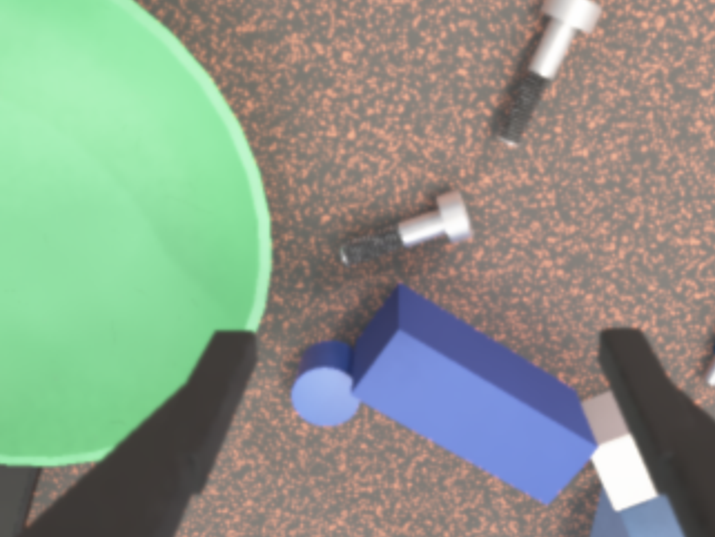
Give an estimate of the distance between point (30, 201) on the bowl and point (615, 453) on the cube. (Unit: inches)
7.8 inches.
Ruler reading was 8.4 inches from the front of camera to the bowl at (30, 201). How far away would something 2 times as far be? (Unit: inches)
16.8 inches.
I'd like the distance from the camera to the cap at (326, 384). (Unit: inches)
8.5 inches.
